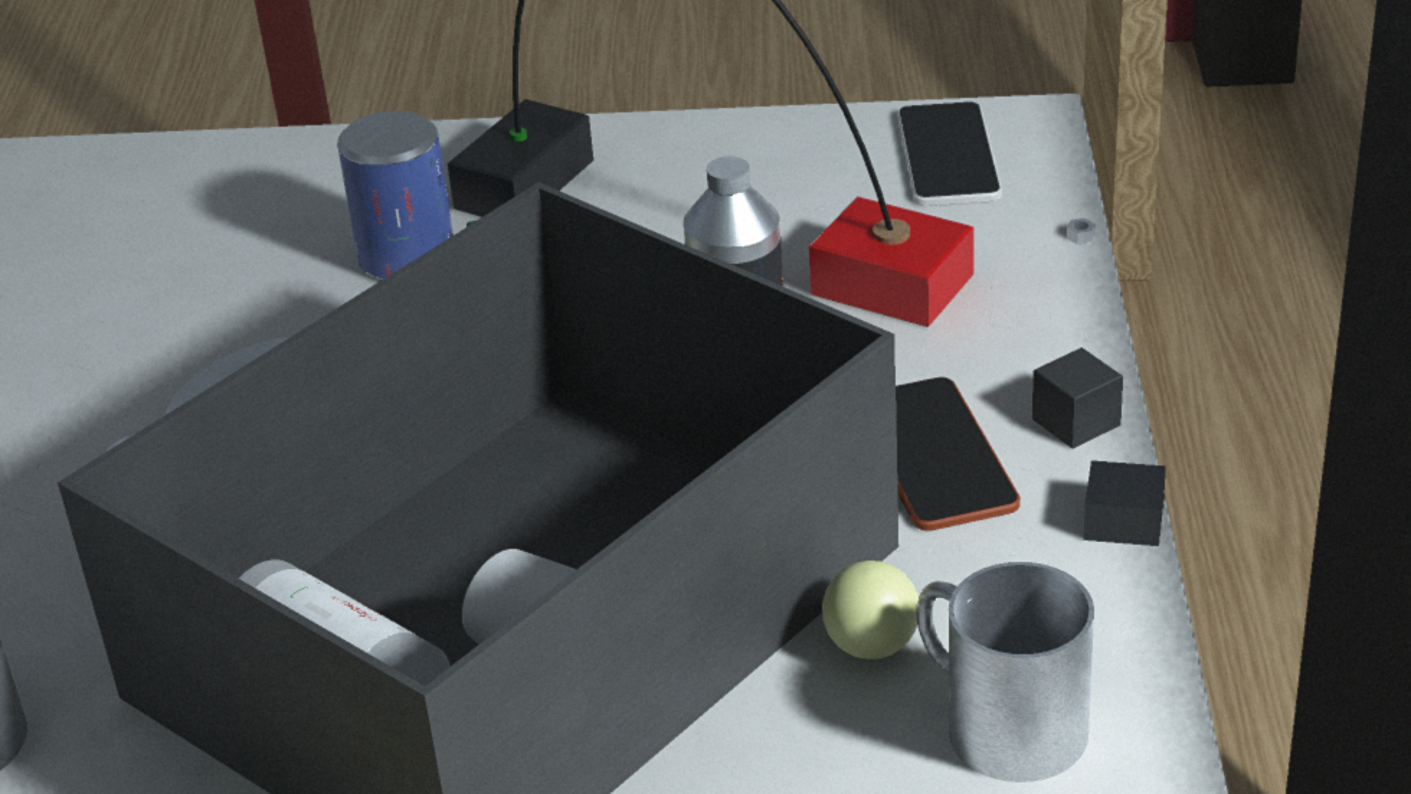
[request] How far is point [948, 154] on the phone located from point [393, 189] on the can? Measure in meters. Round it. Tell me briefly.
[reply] Roughly 0.4 m in a straight line.
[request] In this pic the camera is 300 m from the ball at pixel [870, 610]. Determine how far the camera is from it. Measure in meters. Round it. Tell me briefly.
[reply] I think there's been a mix-up: it looks like 1.5 m, not 300 m.
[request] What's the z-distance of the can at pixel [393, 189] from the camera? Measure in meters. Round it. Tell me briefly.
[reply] The depth is 1.9 m.
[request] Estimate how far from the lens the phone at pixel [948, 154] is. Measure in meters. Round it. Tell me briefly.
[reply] Estimated at 2 m.
